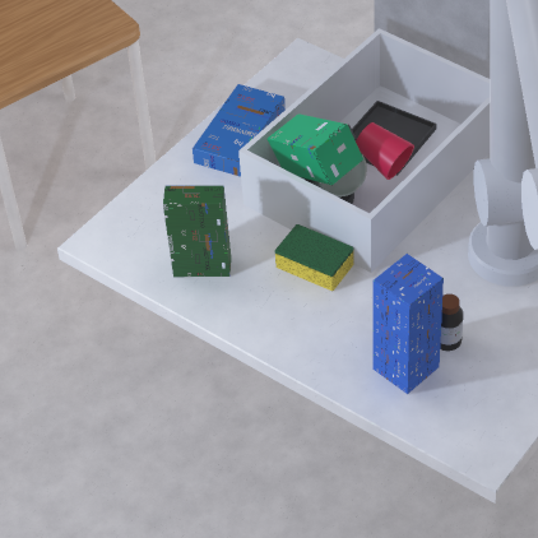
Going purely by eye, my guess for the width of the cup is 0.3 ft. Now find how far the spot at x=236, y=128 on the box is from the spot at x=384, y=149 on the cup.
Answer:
Approx. 1 ft.
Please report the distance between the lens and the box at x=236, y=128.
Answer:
Approx. 8.6 ft.
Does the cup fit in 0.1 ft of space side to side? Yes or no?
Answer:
No.
